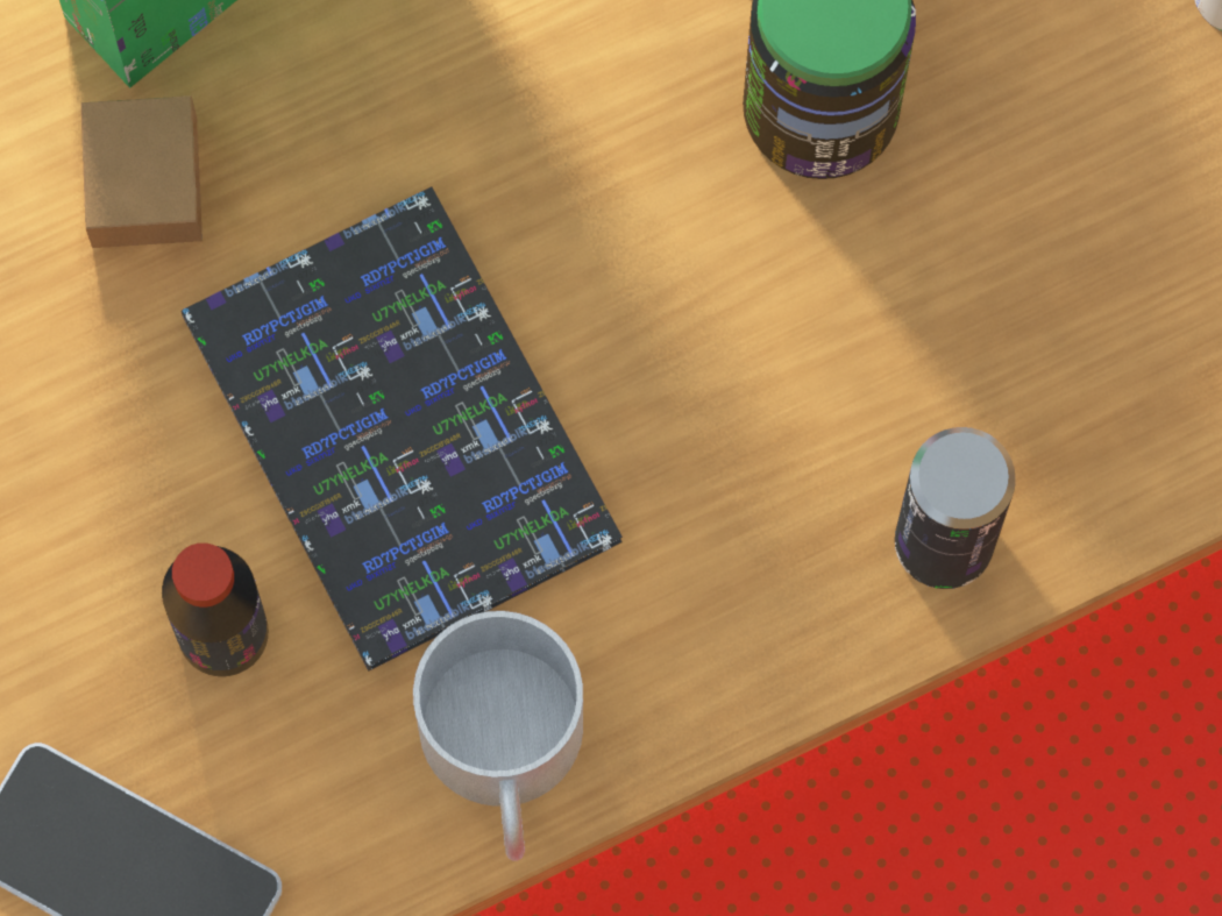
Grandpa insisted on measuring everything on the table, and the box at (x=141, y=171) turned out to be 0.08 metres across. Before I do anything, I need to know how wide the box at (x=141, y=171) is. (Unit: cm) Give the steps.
Real size ≈ 8.0 cm (from the question)
No estimate is needed, so the answer is 8.0 cm.
